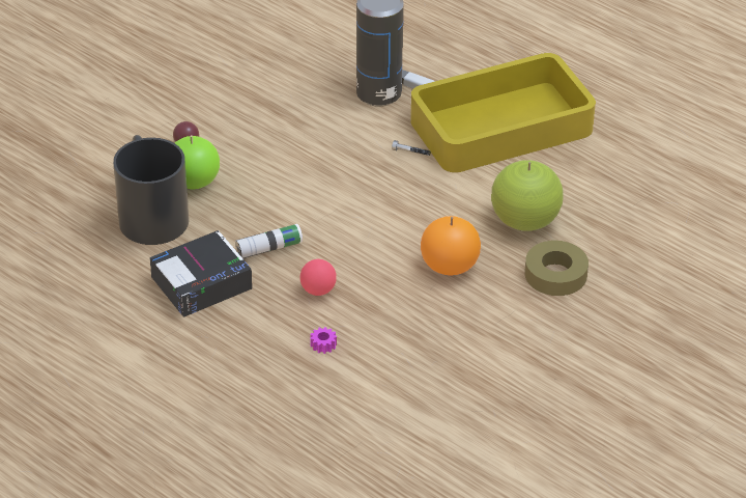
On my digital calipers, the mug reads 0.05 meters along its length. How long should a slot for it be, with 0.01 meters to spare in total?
0.06 meters
